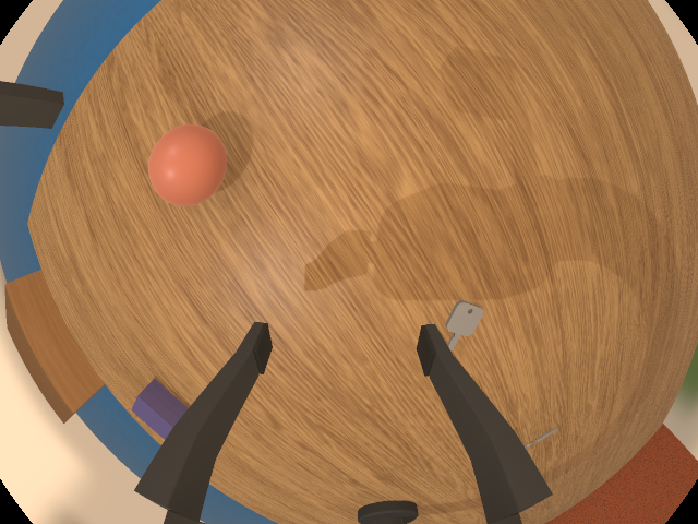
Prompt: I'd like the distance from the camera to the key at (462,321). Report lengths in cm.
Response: 16.5 centimeters.

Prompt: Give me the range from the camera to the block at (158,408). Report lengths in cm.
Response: 17.4 centimeters.

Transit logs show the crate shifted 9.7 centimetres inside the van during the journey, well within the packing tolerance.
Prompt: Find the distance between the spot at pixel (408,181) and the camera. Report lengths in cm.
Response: 14.7 centimeters.

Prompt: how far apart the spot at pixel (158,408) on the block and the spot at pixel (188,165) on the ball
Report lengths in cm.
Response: 23.3 centimeters.

